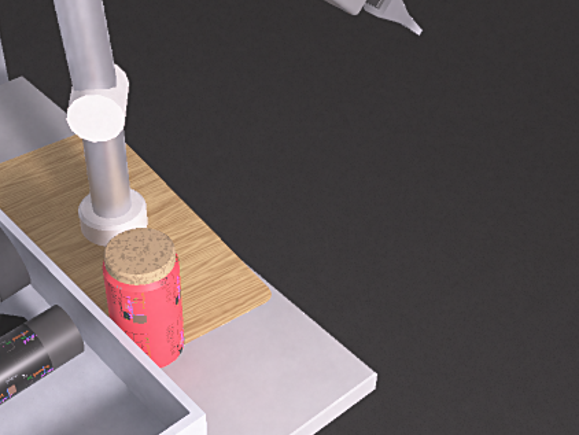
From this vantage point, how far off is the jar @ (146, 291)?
0.916 meters
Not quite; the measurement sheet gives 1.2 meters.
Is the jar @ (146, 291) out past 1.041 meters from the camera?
yes
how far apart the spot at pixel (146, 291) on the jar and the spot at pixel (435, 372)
1.783 meters
